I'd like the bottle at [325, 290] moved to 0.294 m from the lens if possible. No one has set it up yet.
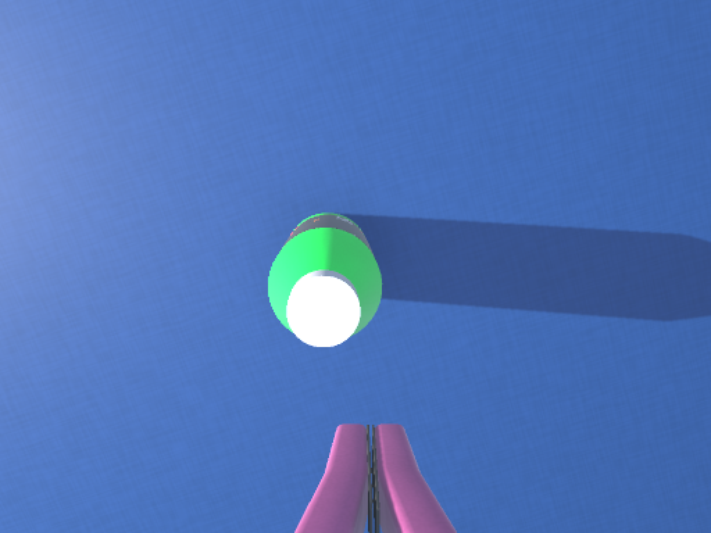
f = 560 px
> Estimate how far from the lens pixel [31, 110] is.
0.35 m
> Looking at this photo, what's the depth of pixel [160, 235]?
0.367 m
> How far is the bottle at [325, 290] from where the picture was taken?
0.224 m
